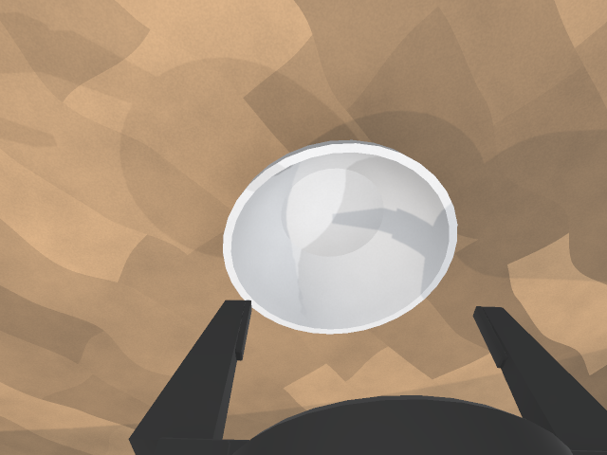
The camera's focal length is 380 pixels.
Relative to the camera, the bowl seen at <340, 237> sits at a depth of 6.8 inches.
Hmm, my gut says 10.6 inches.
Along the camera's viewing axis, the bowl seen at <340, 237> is 6.8 inches out.
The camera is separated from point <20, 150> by 5.9 inches.
